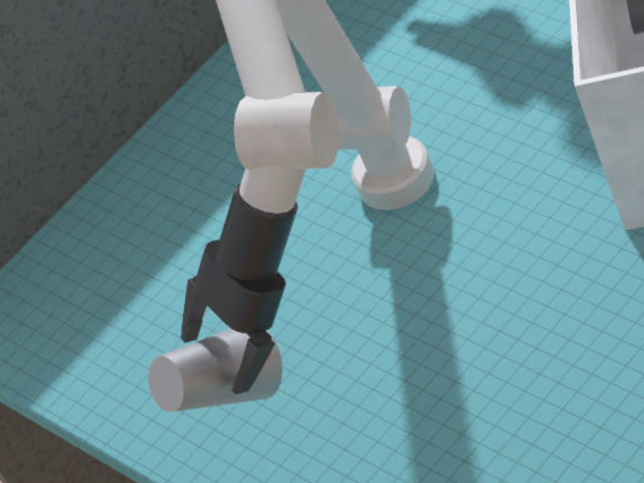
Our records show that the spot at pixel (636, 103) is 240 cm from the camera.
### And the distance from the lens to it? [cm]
240 cm

